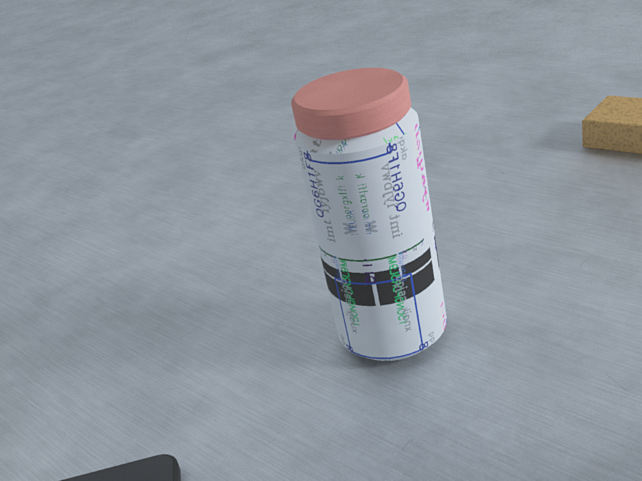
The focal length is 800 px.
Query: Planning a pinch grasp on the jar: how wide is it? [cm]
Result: ~5.9 centimetres.
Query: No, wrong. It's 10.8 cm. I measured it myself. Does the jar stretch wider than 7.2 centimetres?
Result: Yes.
